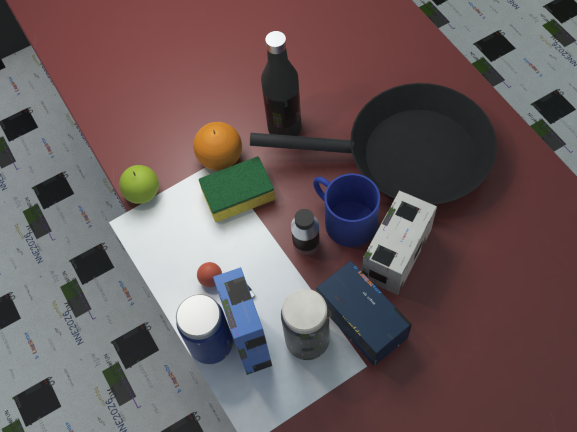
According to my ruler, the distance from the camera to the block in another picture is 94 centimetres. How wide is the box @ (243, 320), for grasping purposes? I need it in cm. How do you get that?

Depth ≈ 100.4 cm
Edge pixels: (229, 326), (258, 315)
Apparent span = √((258 − 229)² + (326 − 315)²) = 31 px
Focal length ≈ 760 px
Real span = depth × apparent span ÷ focal length = 100.4 × 31 ÷ 760 = 4.1 cm
